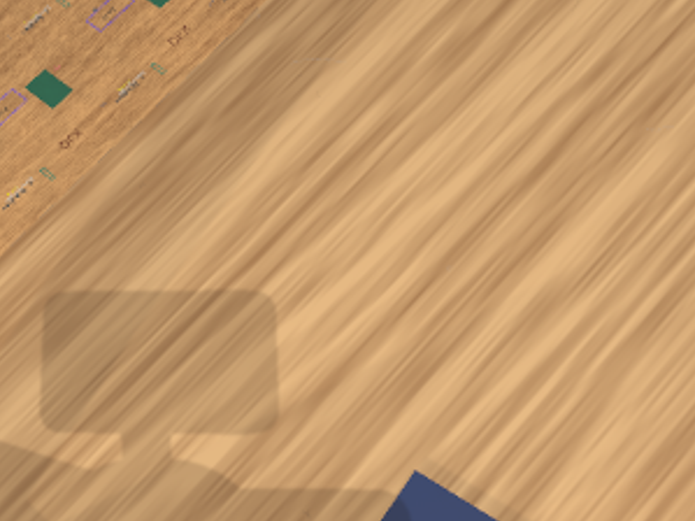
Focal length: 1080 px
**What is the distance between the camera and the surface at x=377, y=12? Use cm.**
About 55.1 cm

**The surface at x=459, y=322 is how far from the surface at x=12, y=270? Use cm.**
About 21.4 cm

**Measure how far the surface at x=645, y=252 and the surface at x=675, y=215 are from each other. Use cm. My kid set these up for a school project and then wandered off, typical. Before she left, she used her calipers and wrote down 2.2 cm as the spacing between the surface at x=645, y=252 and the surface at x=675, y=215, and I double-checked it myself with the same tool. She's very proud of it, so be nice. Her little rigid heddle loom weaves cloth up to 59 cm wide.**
2.2 cm

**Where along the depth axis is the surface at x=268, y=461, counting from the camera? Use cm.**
About 43.8 cm

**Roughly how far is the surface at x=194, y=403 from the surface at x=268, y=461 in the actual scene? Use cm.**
About 4.4 cm

